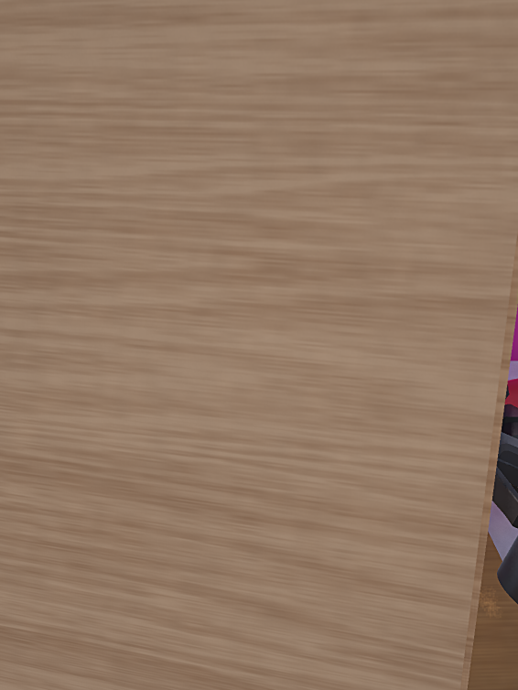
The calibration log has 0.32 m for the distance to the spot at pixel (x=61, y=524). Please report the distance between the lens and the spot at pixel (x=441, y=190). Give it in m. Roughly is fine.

0.22

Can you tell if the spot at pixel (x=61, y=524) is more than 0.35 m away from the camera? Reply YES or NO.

NO

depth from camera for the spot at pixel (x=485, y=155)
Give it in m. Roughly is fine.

0.21

